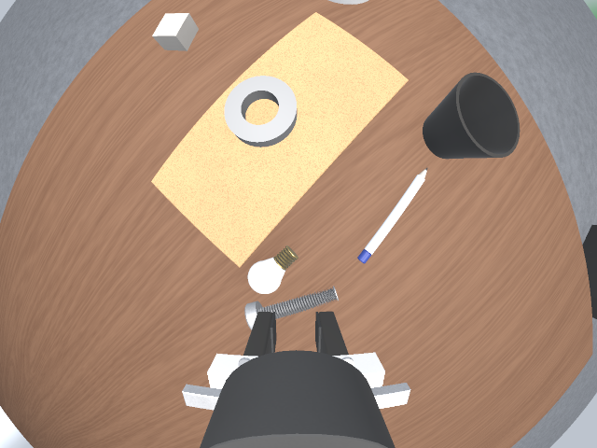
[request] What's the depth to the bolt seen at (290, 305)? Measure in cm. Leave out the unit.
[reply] 23.8
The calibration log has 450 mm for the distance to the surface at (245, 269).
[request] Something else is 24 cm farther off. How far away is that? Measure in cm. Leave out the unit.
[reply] 69
